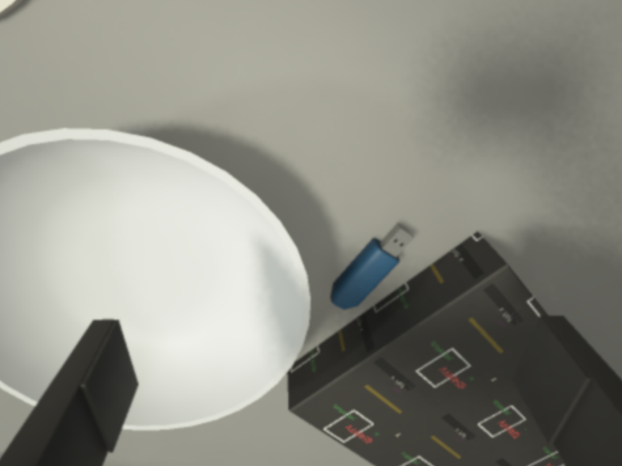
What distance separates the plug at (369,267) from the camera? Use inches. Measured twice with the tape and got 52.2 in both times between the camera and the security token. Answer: 6.9 in
